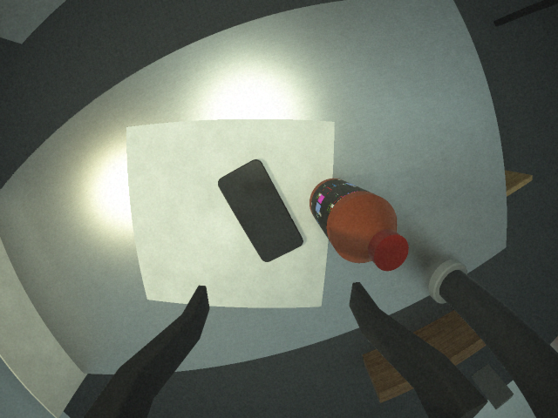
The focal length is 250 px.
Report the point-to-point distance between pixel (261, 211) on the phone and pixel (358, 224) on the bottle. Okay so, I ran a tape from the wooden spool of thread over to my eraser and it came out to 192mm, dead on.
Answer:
168mm
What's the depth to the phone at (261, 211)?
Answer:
338mm
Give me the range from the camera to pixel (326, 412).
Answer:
1664mm
